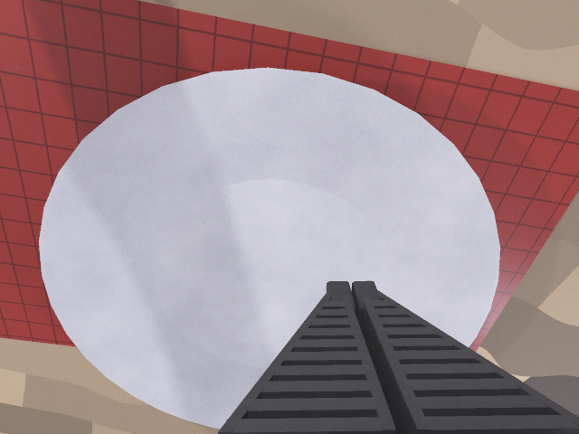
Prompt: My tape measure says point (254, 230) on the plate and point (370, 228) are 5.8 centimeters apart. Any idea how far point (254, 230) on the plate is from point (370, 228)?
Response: 5.8 centimeters

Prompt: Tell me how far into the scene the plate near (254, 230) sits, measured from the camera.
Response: 16.4 centimeters

